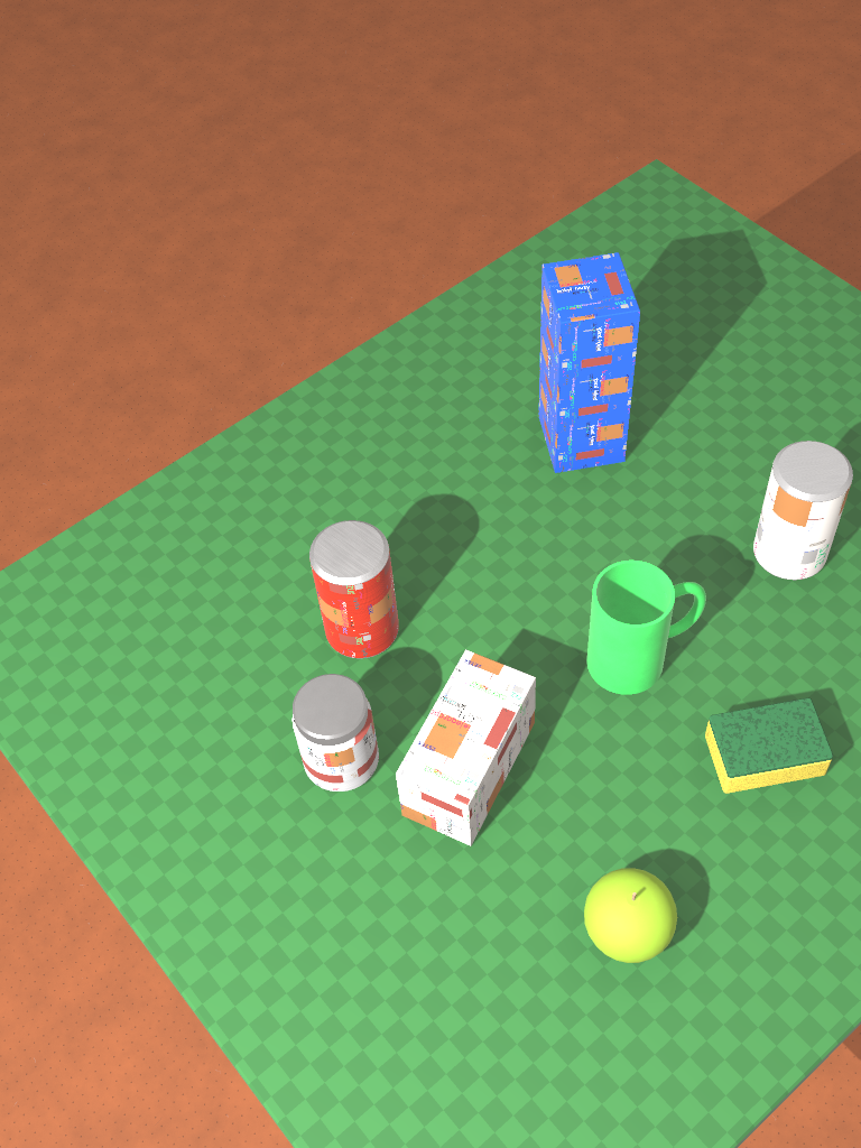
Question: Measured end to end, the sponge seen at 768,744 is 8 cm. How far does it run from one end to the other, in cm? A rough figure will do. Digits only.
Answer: 8

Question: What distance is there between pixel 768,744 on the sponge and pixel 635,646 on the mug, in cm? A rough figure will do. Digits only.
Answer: 12

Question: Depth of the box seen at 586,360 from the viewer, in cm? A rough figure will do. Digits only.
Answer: 104

